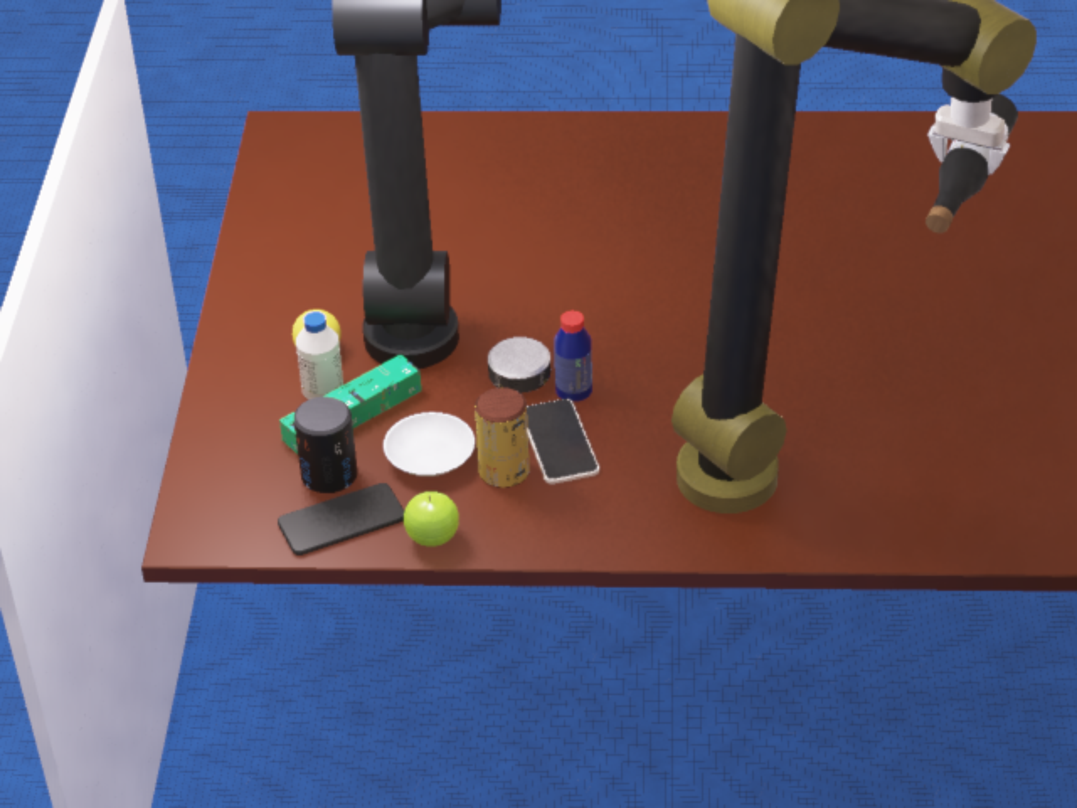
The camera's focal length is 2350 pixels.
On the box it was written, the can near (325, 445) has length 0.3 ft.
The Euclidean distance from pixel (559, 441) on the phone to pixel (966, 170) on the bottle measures 1.5 ft.
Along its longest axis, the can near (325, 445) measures 0.3 ft.
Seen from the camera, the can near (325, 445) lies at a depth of 7.2 ft.
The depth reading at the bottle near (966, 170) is 7.1 ft.
